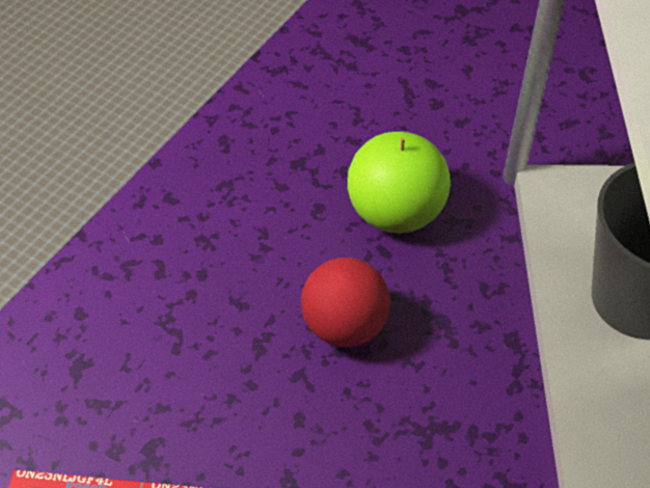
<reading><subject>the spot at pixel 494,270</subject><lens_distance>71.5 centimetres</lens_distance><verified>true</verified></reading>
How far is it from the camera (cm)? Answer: 71.5
